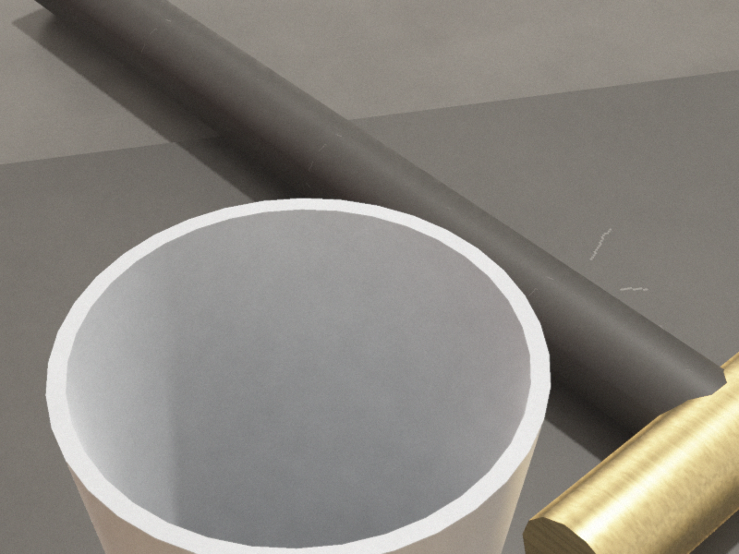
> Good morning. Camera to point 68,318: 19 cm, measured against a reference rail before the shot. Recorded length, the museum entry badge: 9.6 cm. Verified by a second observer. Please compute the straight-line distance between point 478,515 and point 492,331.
approx. 3.6 cm
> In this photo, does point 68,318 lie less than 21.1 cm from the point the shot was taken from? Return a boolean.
true
